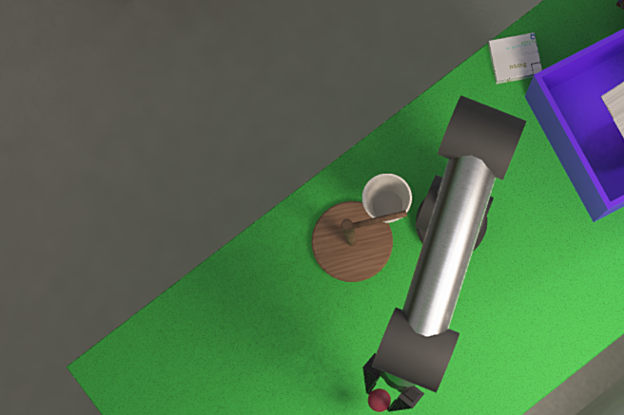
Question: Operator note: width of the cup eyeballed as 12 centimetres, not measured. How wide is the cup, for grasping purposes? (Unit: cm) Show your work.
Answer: Distance ≈ 224.6 cm
Endpoints: (363, 198), (410, 190)
Size in pixels = √((410 − 363)² + (198 − 190)²) = 48 px
Focal length ≈ 1330 px
Actual size = distance × size in pixels / focal length = 224.6 × 48 / 1330 = 8.1 cm
